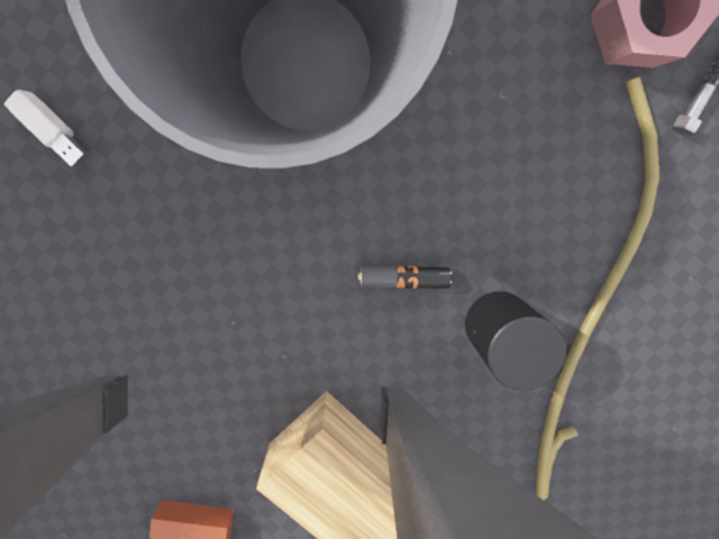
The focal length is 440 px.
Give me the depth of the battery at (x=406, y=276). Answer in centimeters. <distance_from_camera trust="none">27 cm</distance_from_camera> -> The camera is separated from the battery at (x=406, y=276) by 21.2 cm.
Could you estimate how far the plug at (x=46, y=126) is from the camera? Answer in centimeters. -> The distance between the lens and the plug at (x=46, y=126) is 19.2 cm.
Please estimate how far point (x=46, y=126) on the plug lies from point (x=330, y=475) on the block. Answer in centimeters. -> The vector from point (x=46, y=126) on the plug to point (x=330, y=475) on the block has a length of 20.4 cm.
